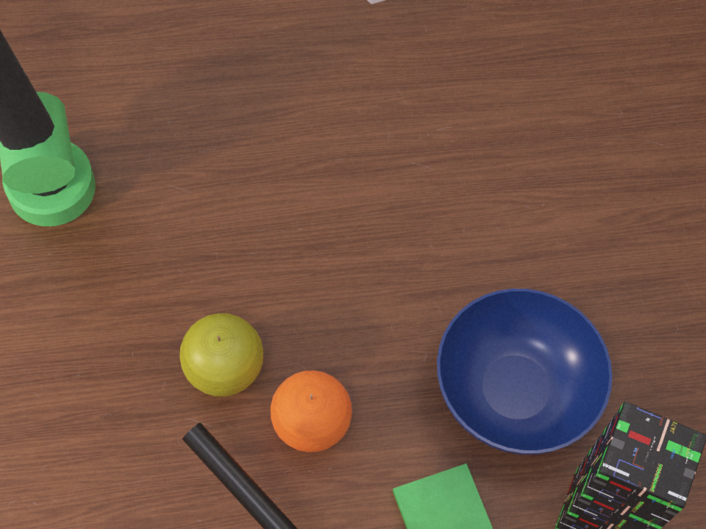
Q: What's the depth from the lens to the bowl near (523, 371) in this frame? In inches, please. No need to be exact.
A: 49
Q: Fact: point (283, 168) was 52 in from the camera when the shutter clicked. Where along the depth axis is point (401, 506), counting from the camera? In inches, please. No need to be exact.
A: 46
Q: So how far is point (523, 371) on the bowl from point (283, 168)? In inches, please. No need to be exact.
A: 13
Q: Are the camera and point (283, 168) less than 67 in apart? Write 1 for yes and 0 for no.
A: 1
